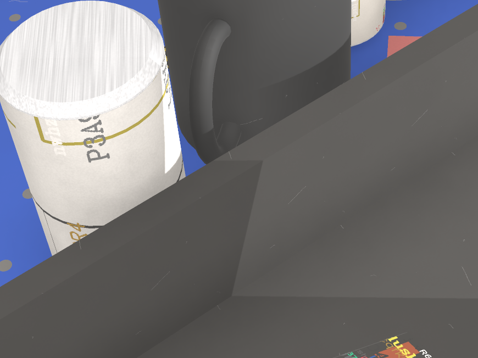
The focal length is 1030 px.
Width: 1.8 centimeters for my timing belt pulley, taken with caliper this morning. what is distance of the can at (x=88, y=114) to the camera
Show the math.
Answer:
Real size ≈ 6.4 cm
Edges: (14, 144), (171, 91)
Apparent size = √((171 - 14)² + (144 - 91)²) = 166 px
Depth = focal length · real size / apparent size = 1030 · 6.4 / 166 = 39.7 cm
